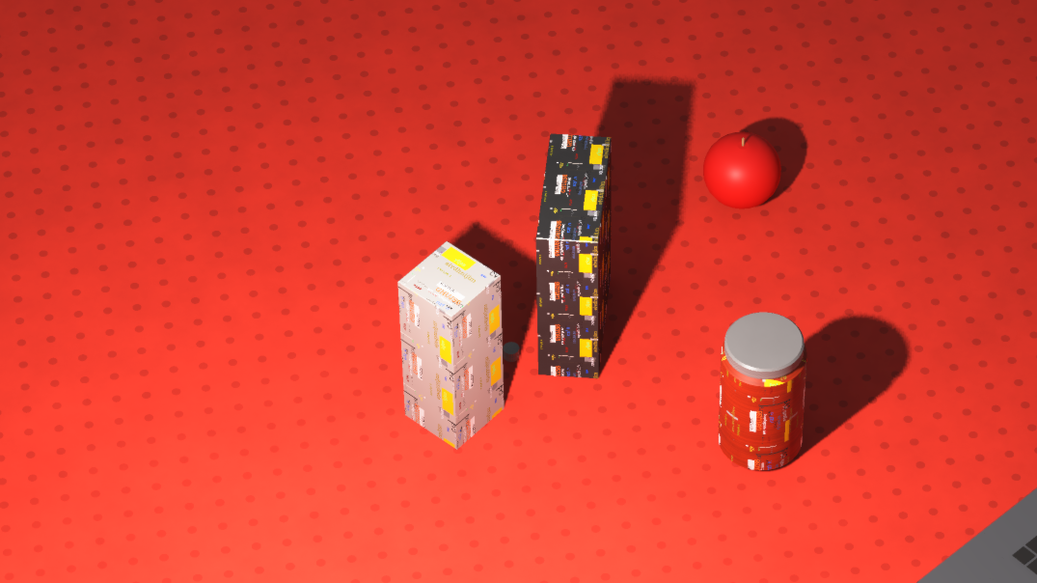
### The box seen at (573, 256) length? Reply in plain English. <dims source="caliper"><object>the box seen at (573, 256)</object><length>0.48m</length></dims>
That's given as 0.48m.

